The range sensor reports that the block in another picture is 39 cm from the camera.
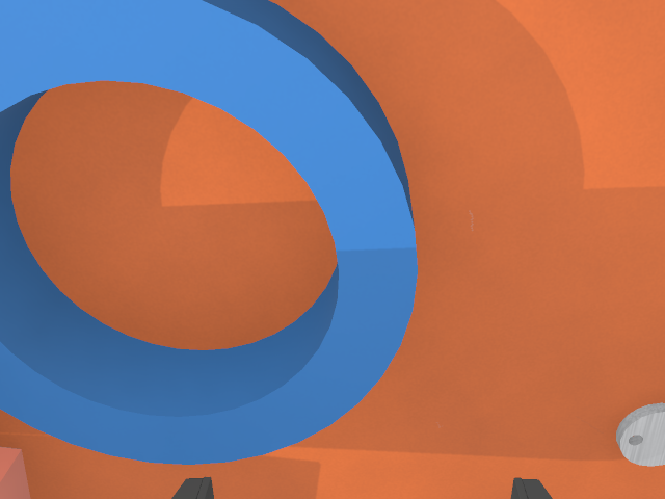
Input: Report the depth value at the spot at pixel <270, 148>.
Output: around 13.5 cm
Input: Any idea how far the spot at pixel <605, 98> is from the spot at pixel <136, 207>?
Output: around 10.5 cm
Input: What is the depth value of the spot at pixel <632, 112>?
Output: around 12.6 cm
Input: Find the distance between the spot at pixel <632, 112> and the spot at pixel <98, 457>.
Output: around 17 cm
